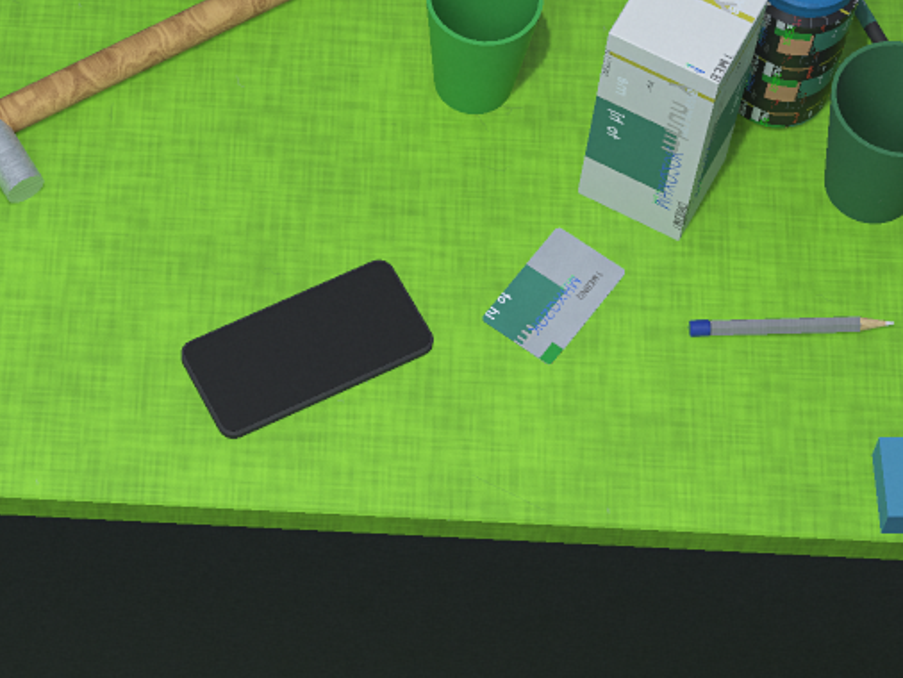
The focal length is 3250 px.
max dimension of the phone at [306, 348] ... 0.15 metres
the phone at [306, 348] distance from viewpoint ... 2.05 metres
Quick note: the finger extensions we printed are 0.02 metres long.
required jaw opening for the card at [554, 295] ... 0.05 metres
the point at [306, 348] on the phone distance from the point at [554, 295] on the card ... 0.17 metres
